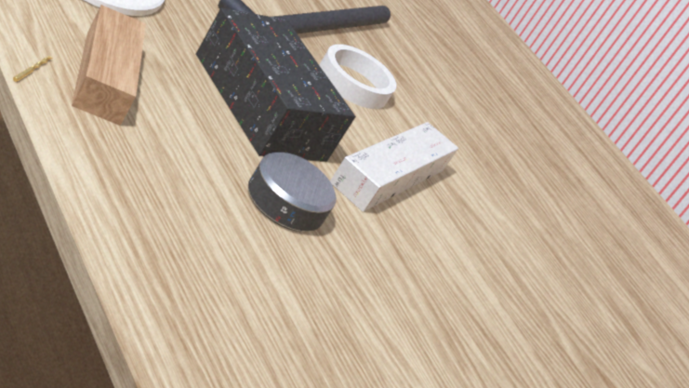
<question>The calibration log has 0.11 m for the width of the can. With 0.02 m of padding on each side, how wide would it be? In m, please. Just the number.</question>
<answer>0.15</answer>
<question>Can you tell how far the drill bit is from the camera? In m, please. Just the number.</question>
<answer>1.65</answer>
